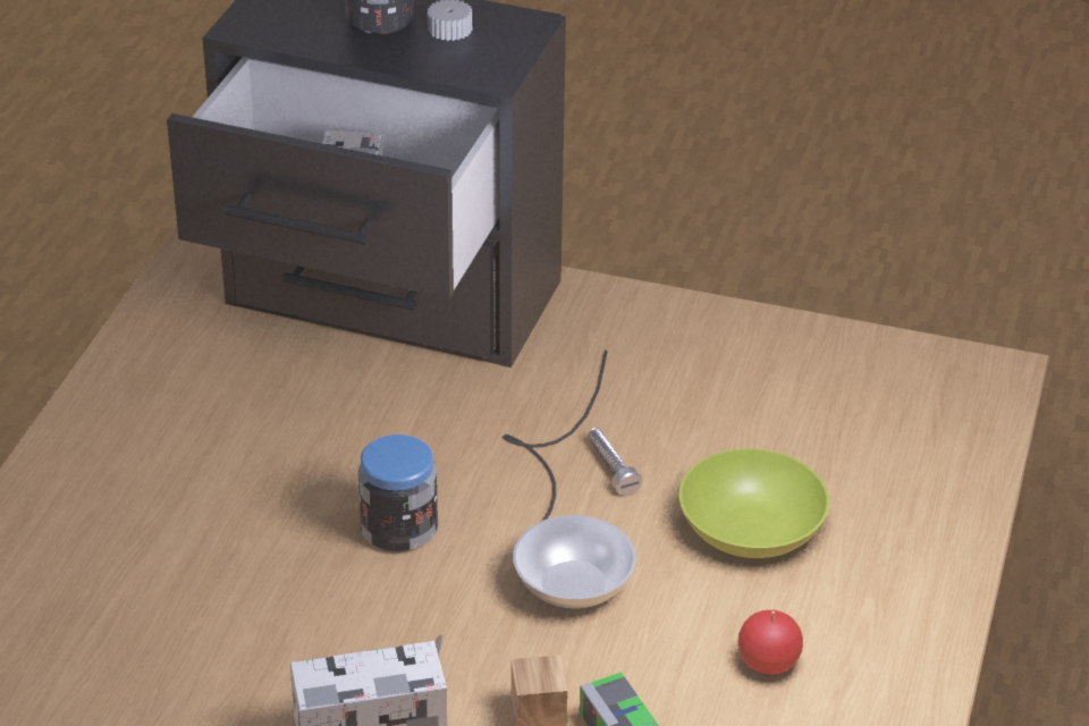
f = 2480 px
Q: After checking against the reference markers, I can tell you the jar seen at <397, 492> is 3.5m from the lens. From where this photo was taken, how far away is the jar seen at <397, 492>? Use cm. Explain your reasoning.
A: Distance ≈ 350.0 cm (as stated)
There's nothing to calculate: the depth is 350.0 cm.
